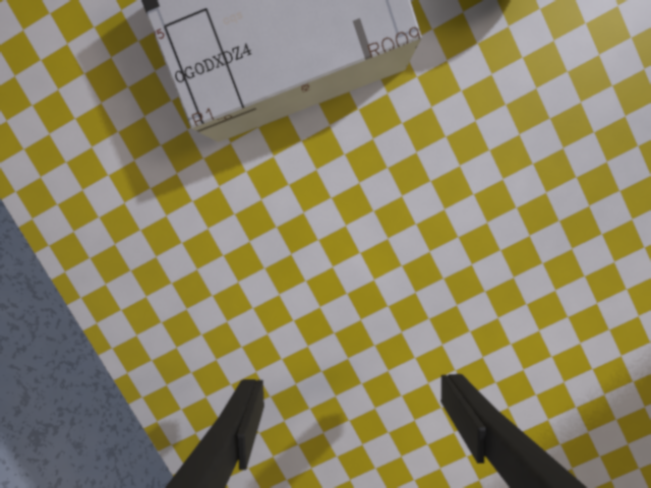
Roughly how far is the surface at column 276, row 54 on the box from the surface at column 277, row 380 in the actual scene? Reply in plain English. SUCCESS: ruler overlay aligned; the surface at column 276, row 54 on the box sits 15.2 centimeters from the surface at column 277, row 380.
As the crow flies, the surface at column 276, row 54 on the box to the surface at column 277, row 380 is 15.2 centimeters.
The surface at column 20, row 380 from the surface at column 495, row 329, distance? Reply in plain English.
A straight line from the surface at column 20, row 380 to the surface at column 495, row 329 would be 60.5 centimeters long.
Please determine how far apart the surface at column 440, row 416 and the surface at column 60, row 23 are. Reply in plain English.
As the crow flies, the surface at column 440, row 416 to the surface at column 60, row 23 is 26.9 centimeters.
